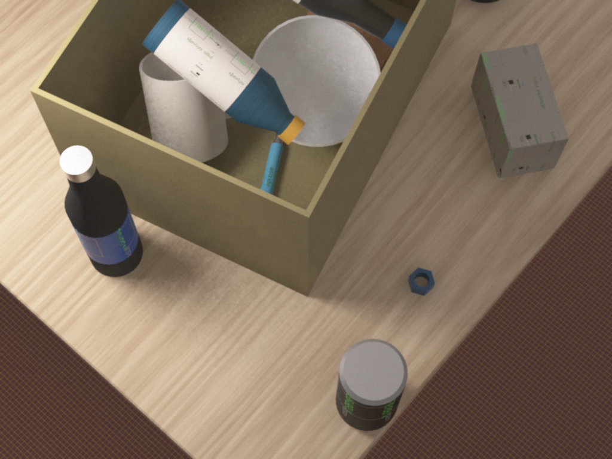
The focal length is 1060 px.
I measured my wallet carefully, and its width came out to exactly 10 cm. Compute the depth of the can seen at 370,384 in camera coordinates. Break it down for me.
Actual size ~ 6.2 cm
Edges: (339, 374), (401, 395)
Size in pixels = sqrt((401 - 339)**2 + (395 - 374)**2) = 65 px
Depth = focal length * actual size / size in pixels = 1060 * 6.2 / 65 = 101.1 cm
